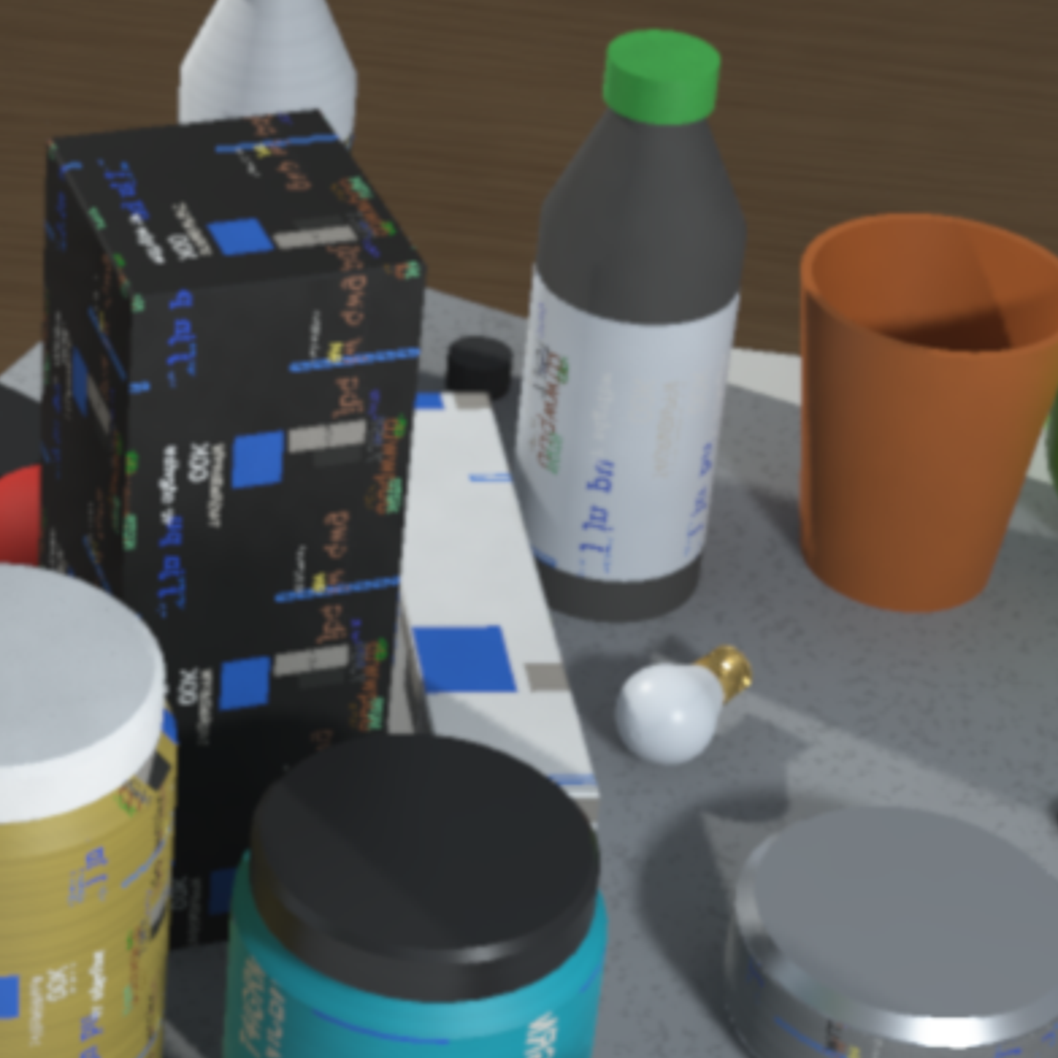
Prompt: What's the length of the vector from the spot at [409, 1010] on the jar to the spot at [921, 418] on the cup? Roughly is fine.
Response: 30 centimetres

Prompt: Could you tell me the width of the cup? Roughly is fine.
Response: 7 centimetres

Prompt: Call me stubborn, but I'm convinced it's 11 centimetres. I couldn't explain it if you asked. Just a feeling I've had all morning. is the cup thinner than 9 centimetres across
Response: yes

